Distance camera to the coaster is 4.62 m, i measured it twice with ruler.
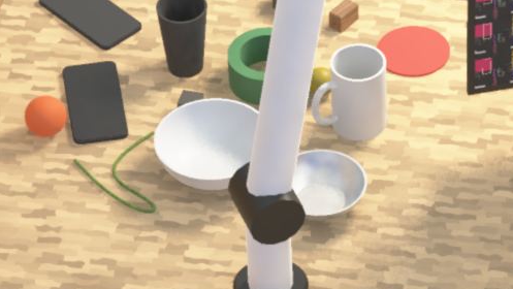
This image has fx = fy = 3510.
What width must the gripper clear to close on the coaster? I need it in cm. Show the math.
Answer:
Distance ≈ 462.0 cm (given)
Edges: (380, 51), (449, 51)
Size in the image = 449 - 380 = 69 px
Real size = distance * size in the image / focal length = 462.0 * 69 / 3510 = 9.1 cm
